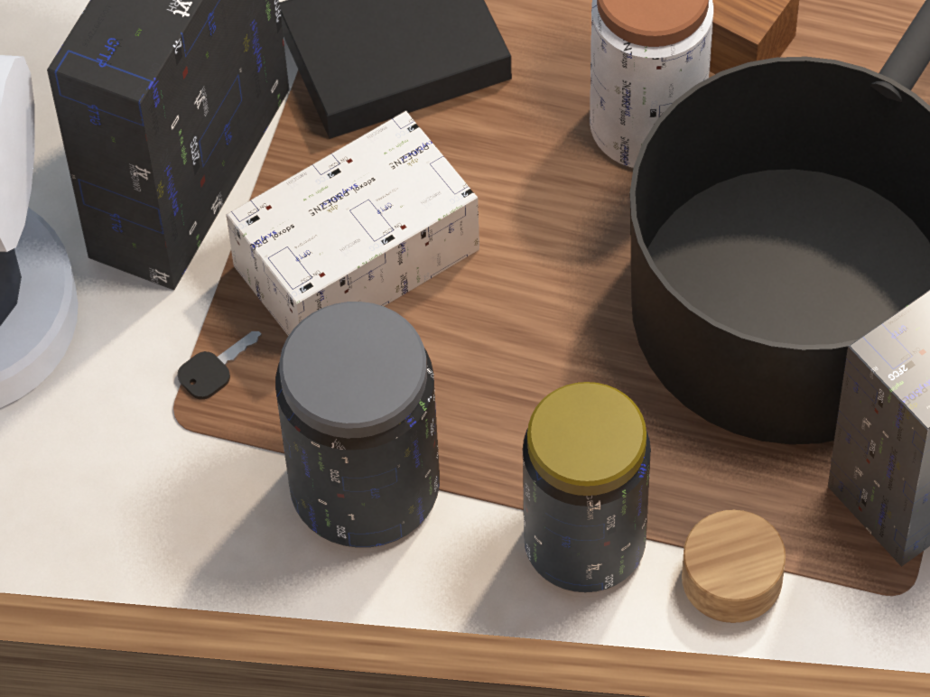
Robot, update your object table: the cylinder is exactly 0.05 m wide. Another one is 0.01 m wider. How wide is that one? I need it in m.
0.06
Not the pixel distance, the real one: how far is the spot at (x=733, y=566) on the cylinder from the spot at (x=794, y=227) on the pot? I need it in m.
0.22
